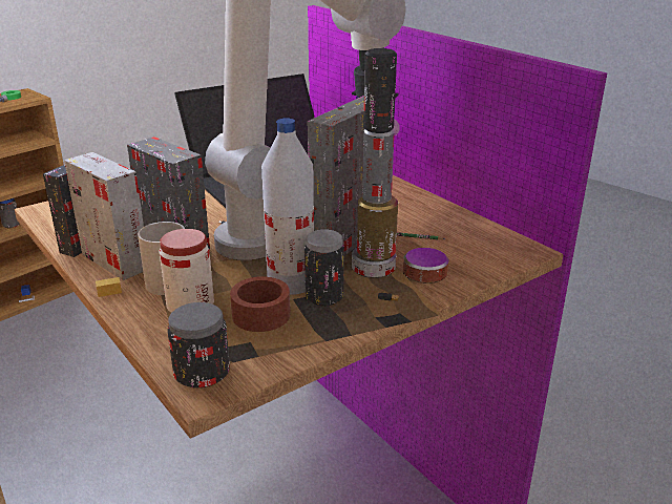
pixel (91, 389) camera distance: 2.399 m
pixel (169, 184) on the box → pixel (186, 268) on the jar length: 0.233 m
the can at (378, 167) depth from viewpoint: 1.224 m
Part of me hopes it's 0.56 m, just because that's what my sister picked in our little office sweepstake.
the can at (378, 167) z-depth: 1.224 m
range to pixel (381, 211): 1.252 m
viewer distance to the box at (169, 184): 1.311 m
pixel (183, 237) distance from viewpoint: 1.17 m
